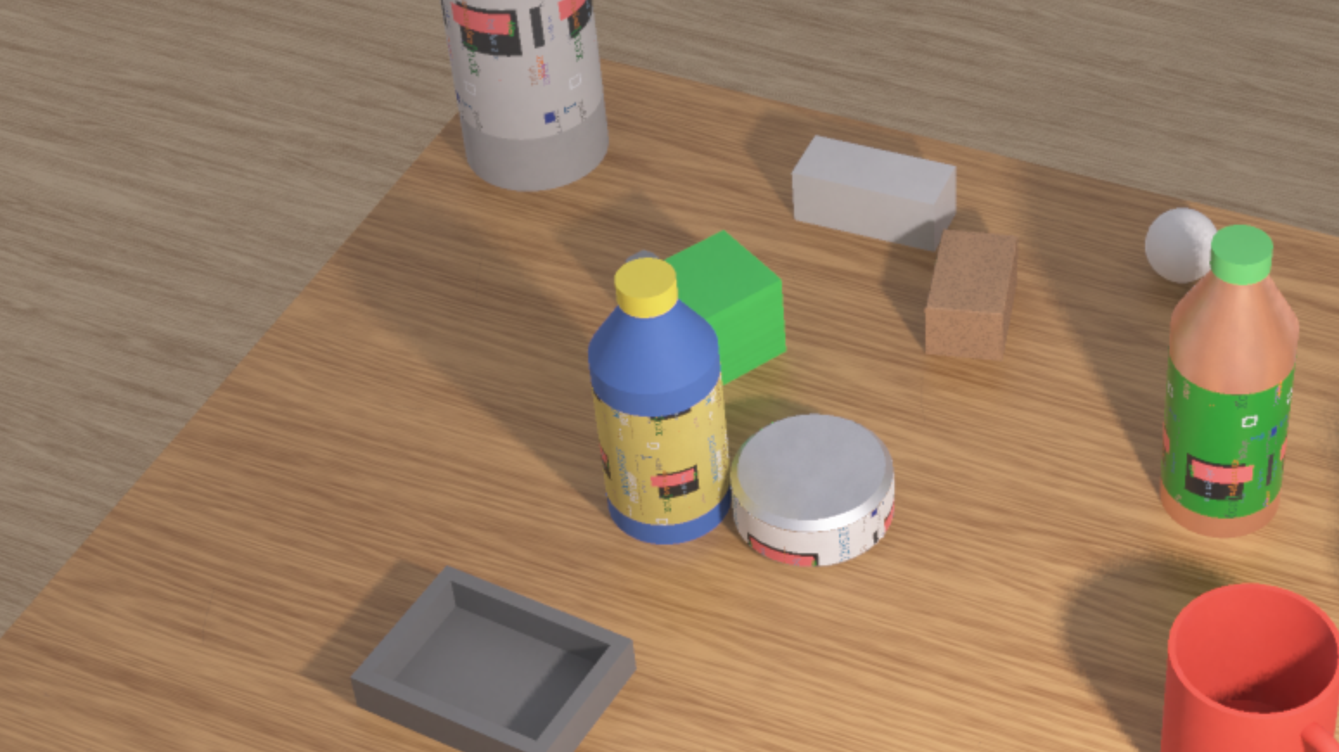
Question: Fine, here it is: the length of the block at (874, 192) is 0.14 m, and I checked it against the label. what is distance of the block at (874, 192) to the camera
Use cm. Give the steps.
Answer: Physical span ≈ 14.0 cm (as stated)
Endpoints: (792, 174), (956, 211)
Span in the image = √((956 - 792)² + (211 - 174)²) = 168 px
Focal length ≈ 2610 px
Depth = focal length × physical span / span in the image = 2610 × 14.0 / 168 = 217.5 cm
